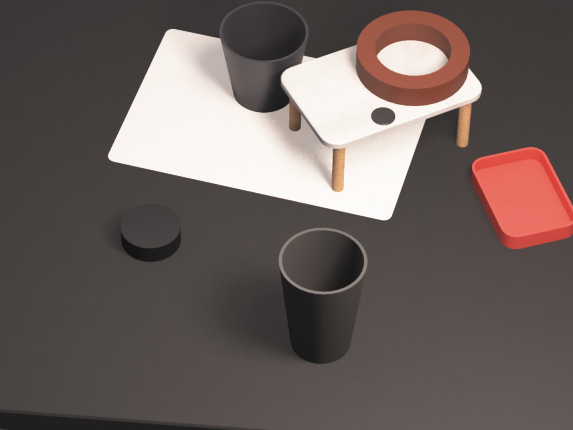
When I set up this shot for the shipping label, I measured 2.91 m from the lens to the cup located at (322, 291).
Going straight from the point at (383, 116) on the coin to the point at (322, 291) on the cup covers 0.35 m.
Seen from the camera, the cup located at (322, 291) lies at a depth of 2.91 m.
